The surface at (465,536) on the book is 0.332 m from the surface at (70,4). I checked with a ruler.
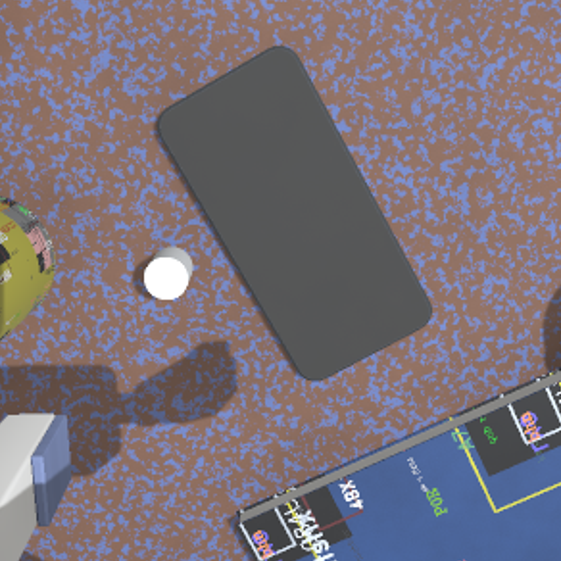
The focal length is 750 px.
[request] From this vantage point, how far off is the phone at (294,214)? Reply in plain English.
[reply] Depth: 0.36 m.
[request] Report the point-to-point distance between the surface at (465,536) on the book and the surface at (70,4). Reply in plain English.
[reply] It comes to 0.332 m.
